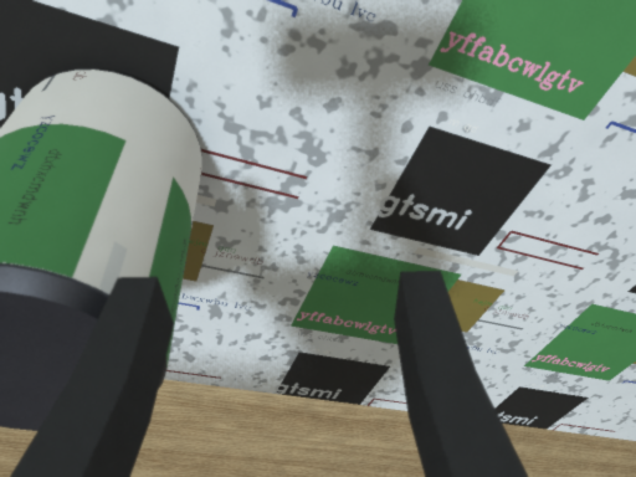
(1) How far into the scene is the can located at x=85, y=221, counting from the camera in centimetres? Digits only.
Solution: 13.3
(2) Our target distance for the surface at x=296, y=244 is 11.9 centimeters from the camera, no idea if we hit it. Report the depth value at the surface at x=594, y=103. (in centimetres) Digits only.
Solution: 21.7
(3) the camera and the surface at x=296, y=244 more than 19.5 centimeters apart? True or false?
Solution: True.
